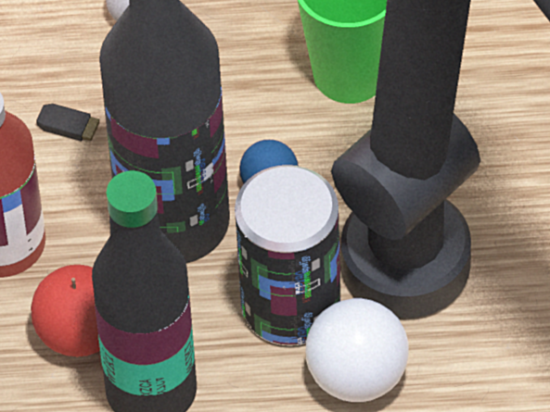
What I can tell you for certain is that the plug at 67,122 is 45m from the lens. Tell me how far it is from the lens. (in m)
Roughly 2.76m. The 45m figure must have the wrong number or unit.
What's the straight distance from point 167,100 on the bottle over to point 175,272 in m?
Looks like 0.11m.
